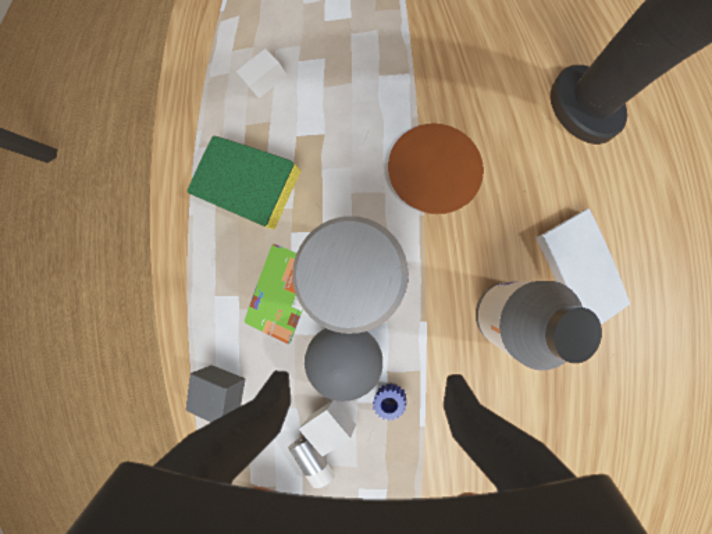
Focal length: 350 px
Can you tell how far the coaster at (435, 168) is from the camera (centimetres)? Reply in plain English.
Roughly 31.4 centimetres.
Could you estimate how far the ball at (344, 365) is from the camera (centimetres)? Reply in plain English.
Somewhere near 25.6 centimetres.
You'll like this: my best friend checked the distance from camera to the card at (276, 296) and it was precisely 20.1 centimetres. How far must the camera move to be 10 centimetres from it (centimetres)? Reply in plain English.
It works out to 10.1 centimetres.
